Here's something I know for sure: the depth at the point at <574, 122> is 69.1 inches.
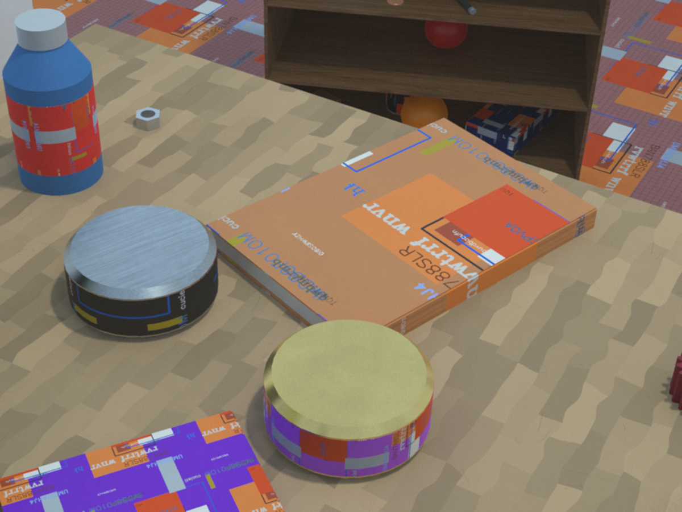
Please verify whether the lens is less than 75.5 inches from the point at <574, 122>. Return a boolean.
true
